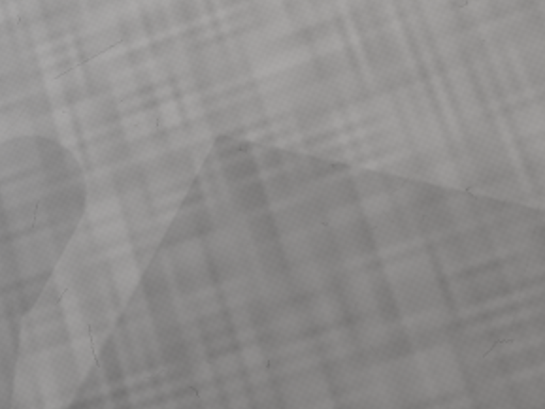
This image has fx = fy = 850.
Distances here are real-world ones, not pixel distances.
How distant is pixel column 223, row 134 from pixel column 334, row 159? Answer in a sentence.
Measured in 3D, the distance from pixel column 334, row 159 to pixel column 223, row 134 is 30 mm.
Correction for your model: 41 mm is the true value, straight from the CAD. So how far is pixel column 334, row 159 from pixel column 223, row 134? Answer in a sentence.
The straight-line distance between pixel column 334, row 159 and pixel column 223, row 134 is 41 mm.
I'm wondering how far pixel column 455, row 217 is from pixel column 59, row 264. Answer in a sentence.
As the crow flies, pixel column 59, row 264 to pixel column 455, row 217 is 140 mm.
